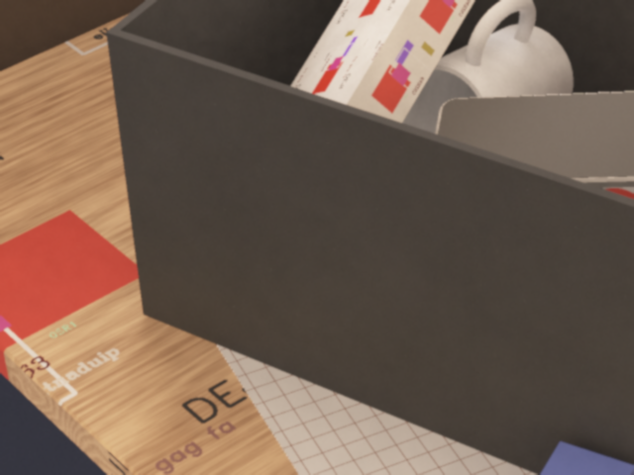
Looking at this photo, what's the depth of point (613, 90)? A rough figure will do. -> 51 in
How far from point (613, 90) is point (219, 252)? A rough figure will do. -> 11 in
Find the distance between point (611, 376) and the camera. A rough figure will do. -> 43 in
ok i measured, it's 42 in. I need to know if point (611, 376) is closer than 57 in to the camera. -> yes
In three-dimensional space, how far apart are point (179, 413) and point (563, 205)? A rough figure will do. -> 12 in
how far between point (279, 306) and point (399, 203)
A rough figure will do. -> 6 in
